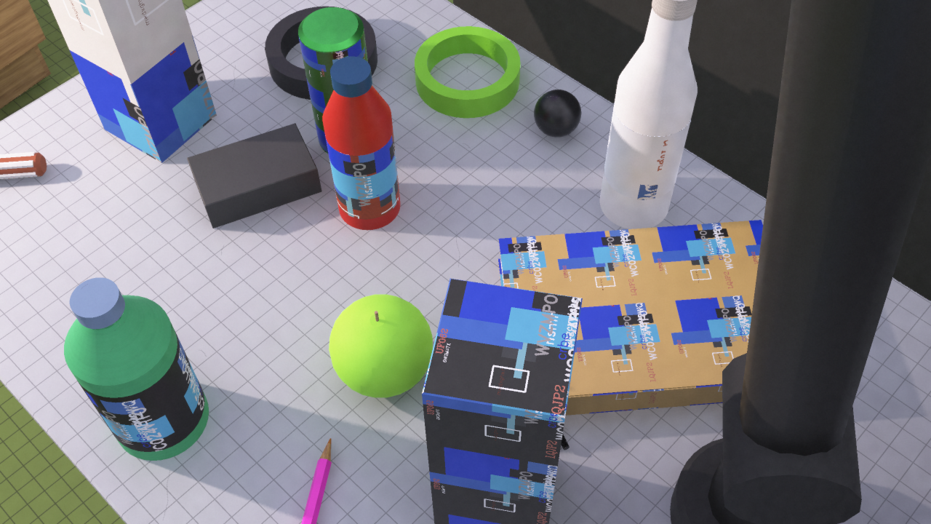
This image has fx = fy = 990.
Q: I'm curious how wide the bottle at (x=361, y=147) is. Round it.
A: 5 centimeters
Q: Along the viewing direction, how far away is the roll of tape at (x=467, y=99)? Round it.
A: 90 centimeters
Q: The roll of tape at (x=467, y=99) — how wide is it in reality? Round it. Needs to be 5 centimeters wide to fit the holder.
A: 10 centimeters
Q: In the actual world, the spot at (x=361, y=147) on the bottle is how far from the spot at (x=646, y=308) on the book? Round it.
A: 25 centimeters
